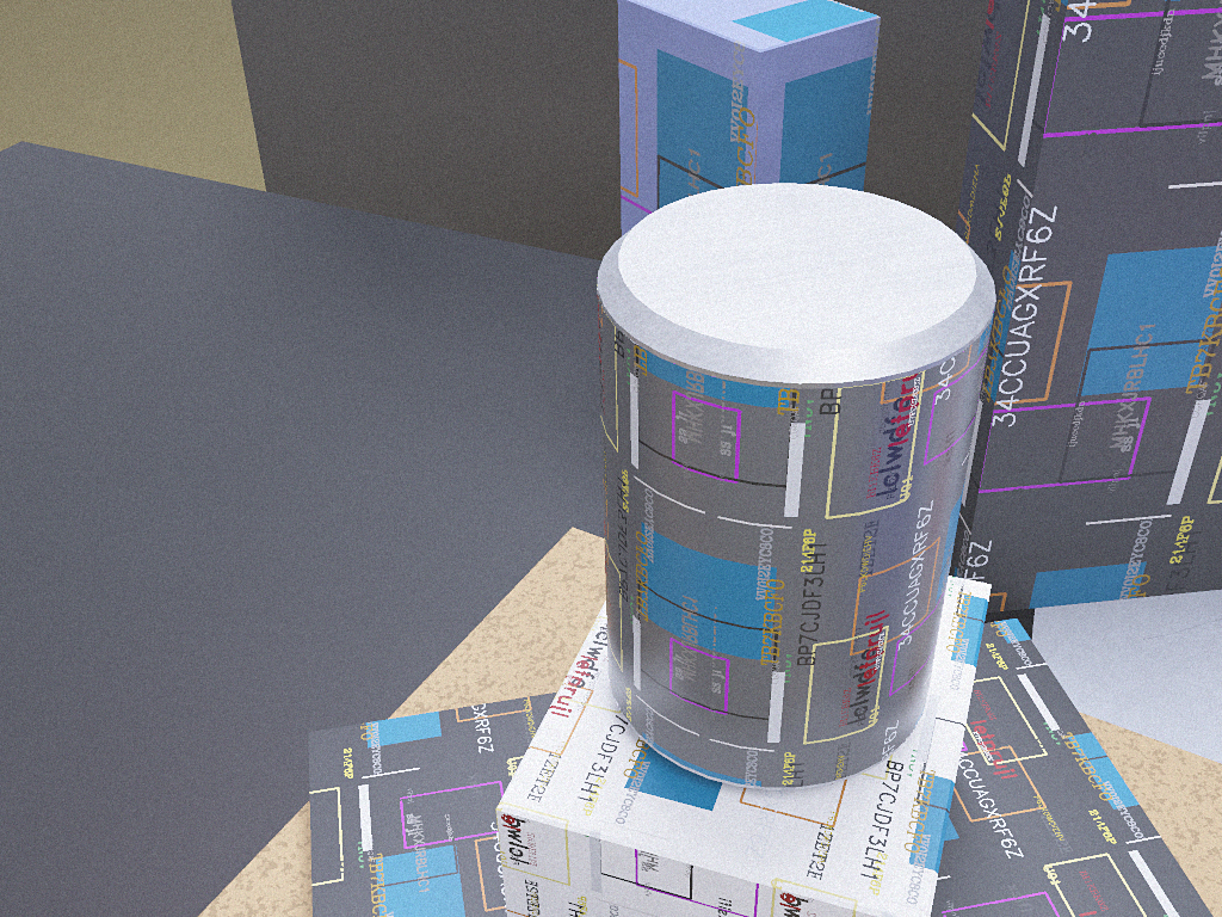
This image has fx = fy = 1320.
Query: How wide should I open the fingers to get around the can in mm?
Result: 70
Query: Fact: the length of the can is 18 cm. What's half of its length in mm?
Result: 90
